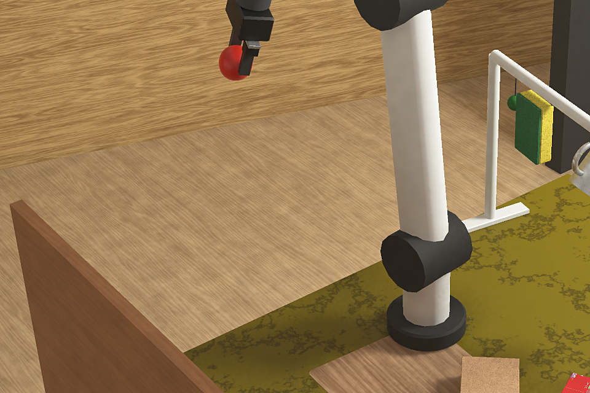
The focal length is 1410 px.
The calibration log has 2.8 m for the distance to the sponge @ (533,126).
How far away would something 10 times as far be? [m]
28 m
